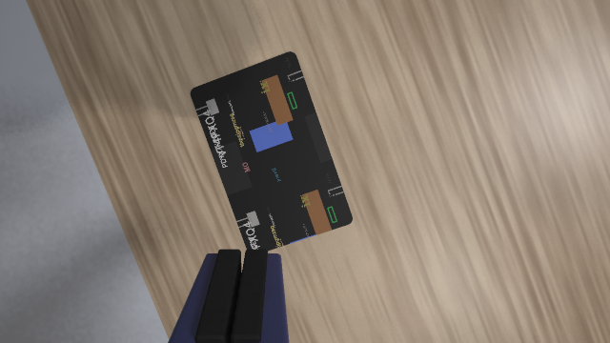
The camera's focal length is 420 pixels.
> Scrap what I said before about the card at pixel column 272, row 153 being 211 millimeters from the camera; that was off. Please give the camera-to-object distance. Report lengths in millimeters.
201 millimeters
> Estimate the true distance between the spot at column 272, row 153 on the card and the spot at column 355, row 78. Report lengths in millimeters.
52 millimeters
